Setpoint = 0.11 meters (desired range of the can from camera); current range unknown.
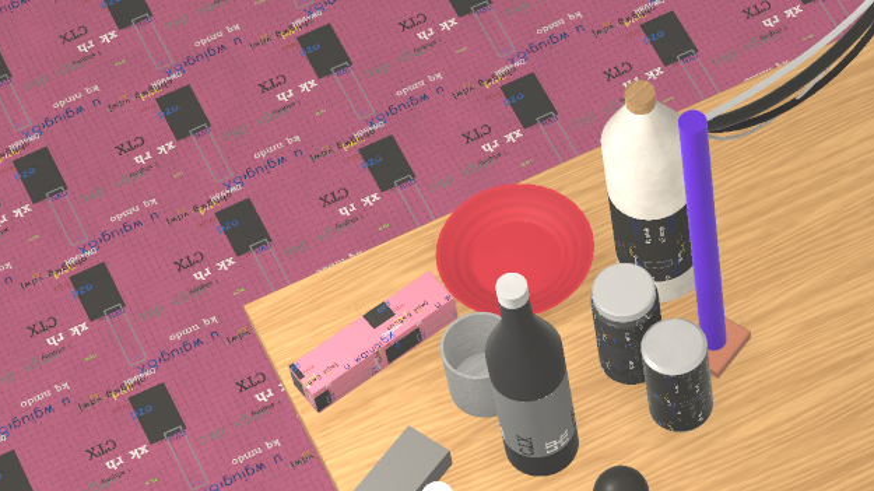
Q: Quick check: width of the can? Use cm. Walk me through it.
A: Distance ≈ 338.8 cm
Endpoints: (644, 379), (709, 371)
Span in the image = √((709 − 644)² + (379 − 371)²) = 65 px
Focal length ≈ 3410 px
True span = distance × span in the image ÷ focal length = 338.8 × 65 ÷ 3410 = 6.5 cm
